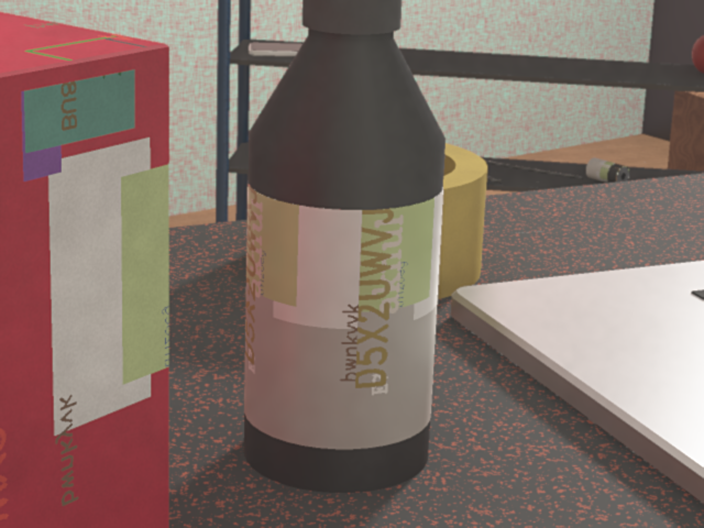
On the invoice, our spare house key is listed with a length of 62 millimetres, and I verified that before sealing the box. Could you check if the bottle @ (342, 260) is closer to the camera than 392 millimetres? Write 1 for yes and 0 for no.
0
